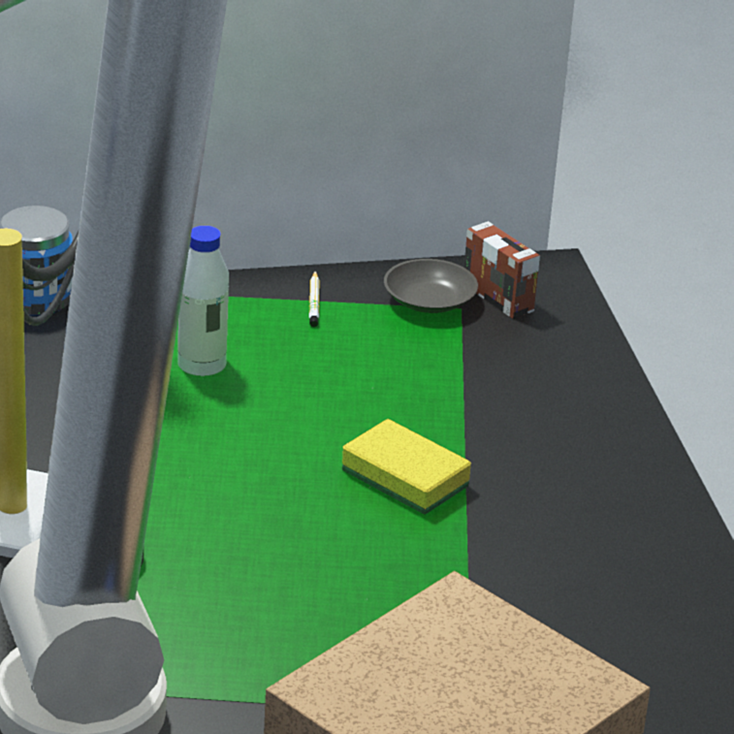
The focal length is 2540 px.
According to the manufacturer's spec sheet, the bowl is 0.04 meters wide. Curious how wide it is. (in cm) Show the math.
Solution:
Actual span: about 4.0 cm (as stated)
So the width is 4.0 cm.
